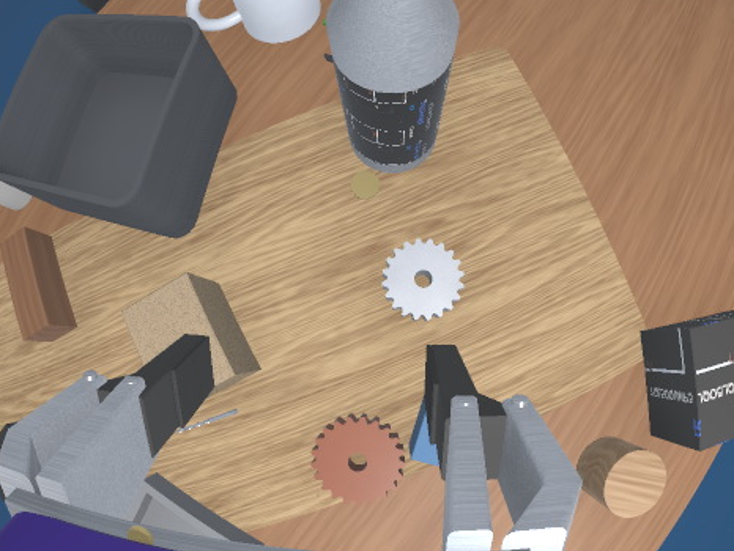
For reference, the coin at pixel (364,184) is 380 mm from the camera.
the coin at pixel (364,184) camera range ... 380 mm
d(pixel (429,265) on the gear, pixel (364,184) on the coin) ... 88 mm
